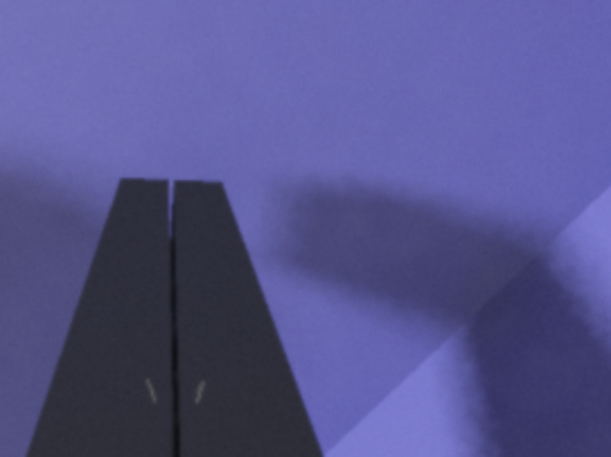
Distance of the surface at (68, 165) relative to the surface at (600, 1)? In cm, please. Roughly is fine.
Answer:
Around 8 cm.
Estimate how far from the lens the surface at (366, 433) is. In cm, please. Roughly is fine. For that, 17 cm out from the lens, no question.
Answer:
The camera is 17 cm from the surface at (366, 433).
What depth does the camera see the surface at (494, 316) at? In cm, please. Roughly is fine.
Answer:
Depth: 15 cm.
